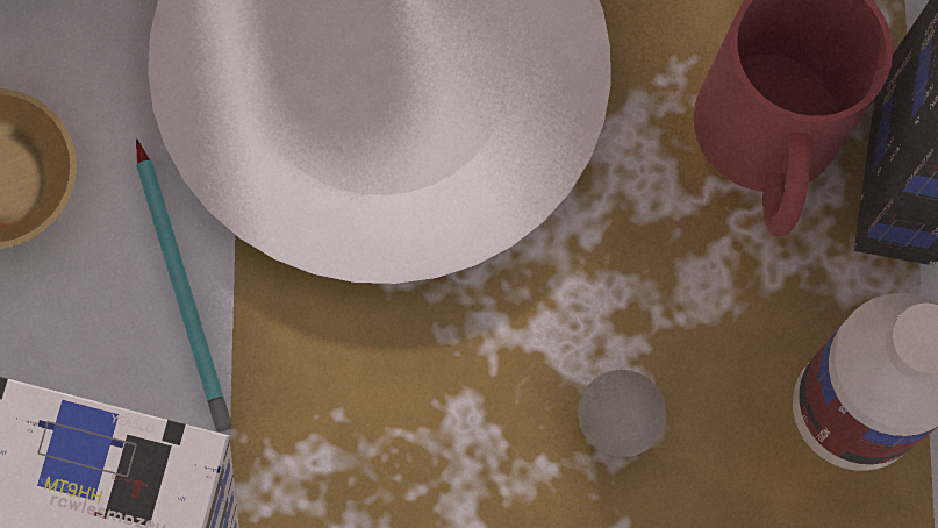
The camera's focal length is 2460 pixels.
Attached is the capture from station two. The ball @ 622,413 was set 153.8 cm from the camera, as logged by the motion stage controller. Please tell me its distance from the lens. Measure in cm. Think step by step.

Distance = 153.8 cm (from the question)
So the depth is 153.8 cm.
